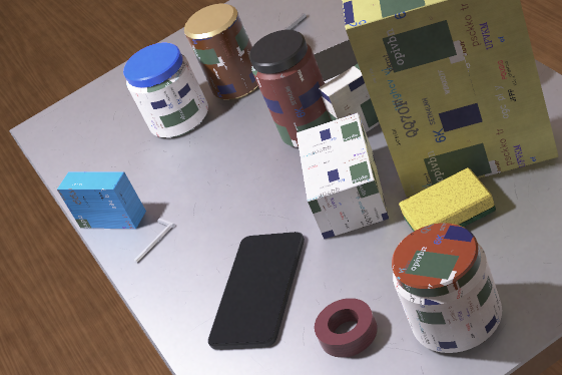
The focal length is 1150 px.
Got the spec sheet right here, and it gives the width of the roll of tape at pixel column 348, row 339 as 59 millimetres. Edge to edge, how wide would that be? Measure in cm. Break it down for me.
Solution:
True size = 5.9 cm (from the question)
There's nothing to calculate: the width is 5.9 cm.
